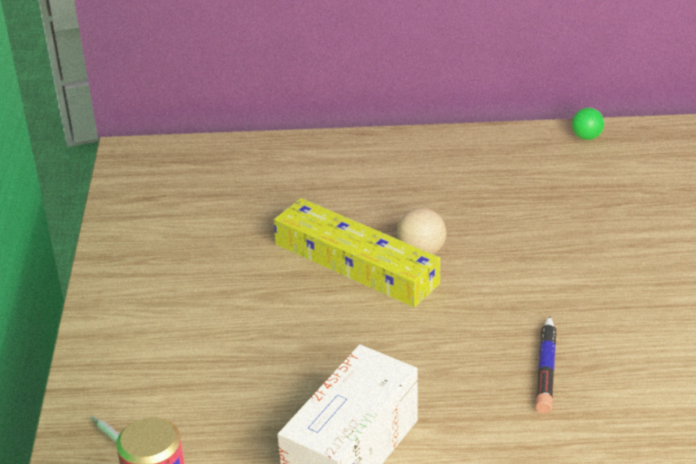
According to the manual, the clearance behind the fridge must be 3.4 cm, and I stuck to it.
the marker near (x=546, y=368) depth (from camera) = 134 cm
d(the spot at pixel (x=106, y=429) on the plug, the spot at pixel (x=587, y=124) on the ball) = 71 cm
